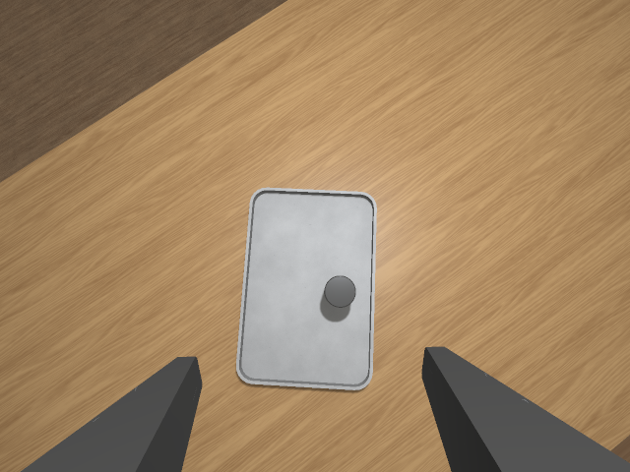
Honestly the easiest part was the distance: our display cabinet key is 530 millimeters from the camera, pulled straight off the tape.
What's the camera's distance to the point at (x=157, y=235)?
That's 462 millimeters.
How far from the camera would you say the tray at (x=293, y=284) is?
Roughly 445 millimeters from the viewpoint.
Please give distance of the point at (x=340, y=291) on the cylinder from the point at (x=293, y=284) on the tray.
82 millimeters
